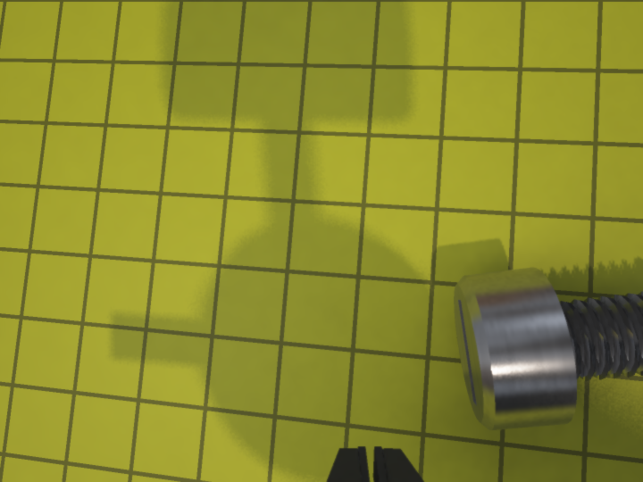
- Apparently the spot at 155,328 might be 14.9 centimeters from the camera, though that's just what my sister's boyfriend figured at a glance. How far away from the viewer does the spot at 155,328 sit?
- 15.6 centimeters.
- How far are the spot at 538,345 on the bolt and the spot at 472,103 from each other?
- 7.8 centimeters.
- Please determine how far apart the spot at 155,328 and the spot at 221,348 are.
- 2.3 centimeters.
